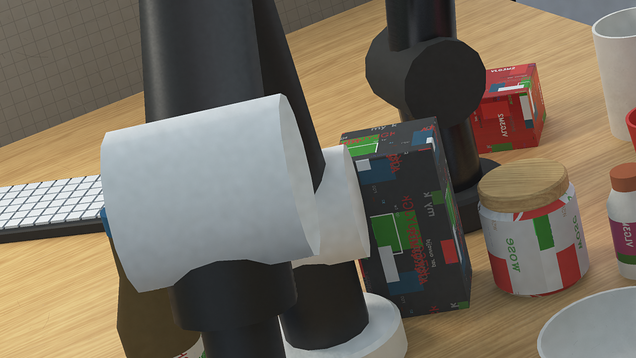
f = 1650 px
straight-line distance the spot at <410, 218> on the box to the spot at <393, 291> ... 7.2 centimeters.
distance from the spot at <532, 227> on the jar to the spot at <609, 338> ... 12.5 centimeters.
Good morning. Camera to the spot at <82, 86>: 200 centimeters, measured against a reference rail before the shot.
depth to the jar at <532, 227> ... 129.5 centimeters.
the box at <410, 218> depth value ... 131 centimeters.
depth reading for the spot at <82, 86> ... 200 centimeters.
